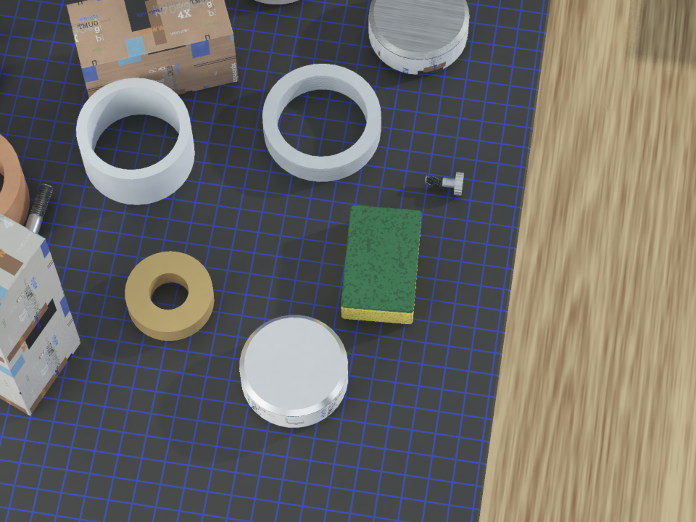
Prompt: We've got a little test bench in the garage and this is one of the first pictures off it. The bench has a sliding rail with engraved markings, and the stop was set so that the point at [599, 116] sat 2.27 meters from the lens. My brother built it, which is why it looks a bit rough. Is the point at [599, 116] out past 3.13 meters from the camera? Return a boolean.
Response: False

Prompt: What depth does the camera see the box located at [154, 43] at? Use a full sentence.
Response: The range from the camera to the box located at [154, 43] is 1.48 meters.

